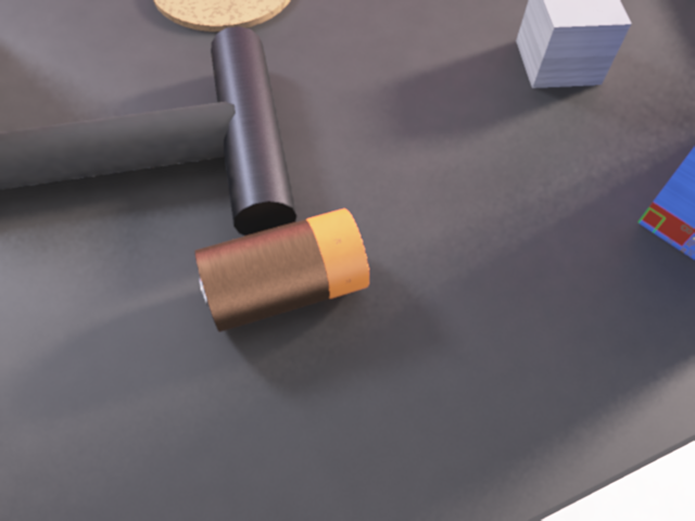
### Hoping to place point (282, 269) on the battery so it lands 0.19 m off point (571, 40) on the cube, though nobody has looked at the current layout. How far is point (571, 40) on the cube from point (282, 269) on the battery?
0.186 m

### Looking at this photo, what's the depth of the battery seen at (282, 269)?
0.218 m

